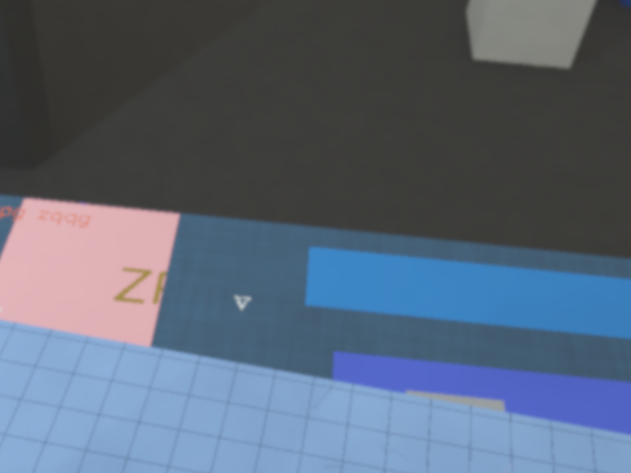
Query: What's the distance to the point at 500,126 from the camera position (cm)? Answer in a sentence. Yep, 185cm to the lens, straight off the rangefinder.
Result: The camera is separated from the point at 500,126 by 185cm.
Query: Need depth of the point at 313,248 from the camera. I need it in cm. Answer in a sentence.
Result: The camera sees the point at 313,248 at a depth of 36cm.
